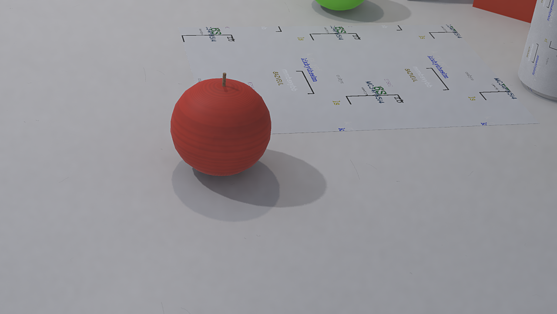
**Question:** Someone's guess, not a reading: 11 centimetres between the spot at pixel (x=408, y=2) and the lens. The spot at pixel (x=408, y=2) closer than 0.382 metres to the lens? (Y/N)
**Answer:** N

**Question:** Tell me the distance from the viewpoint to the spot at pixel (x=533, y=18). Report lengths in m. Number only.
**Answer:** 0.825

